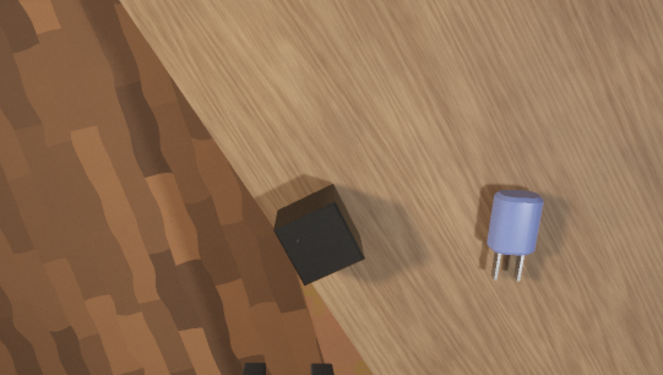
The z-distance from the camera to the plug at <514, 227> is 312 mm.
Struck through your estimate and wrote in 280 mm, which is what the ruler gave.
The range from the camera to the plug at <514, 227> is 280 mm.
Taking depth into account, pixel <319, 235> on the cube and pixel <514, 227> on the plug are 94 mm apart.
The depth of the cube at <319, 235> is 263 mm.
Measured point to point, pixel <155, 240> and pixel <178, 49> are 777 mm apart.
